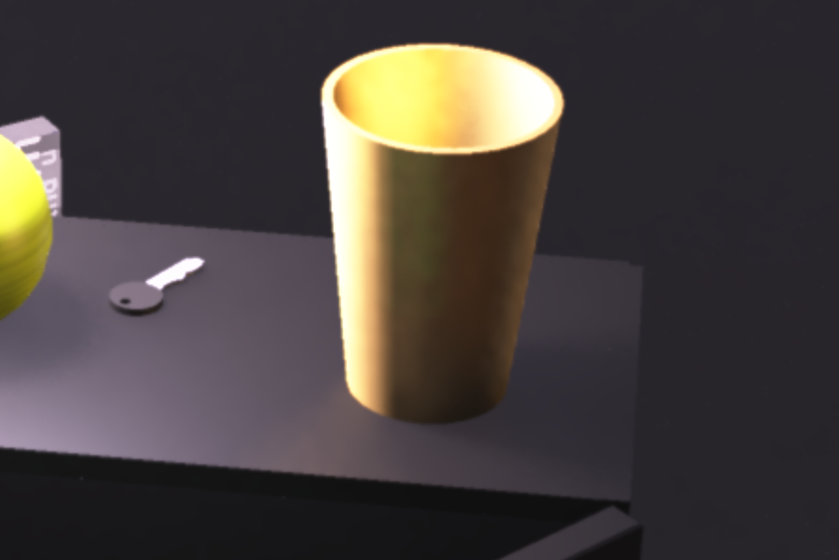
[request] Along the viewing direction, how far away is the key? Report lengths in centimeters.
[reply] Around 110.3 centimetres.
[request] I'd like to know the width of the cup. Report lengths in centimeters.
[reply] Around 6.5 centimetres.
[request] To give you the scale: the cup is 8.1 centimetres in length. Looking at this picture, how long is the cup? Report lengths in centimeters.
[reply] 8.1 centimetres.
